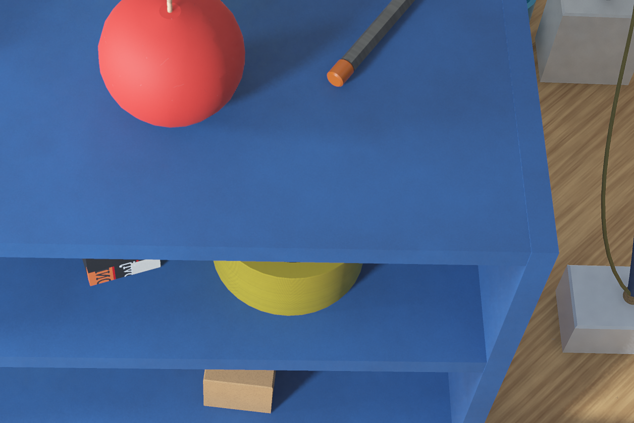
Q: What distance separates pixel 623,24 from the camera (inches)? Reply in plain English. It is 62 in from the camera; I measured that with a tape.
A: The z-distance from the camera to pixel 623,24 is 62 in.
